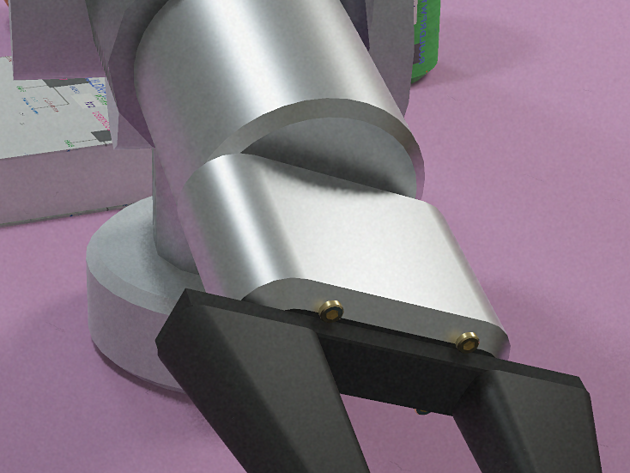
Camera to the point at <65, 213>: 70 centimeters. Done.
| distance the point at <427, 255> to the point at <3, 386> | 25 centimeters |
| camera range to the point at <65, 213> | 70 centimeters |
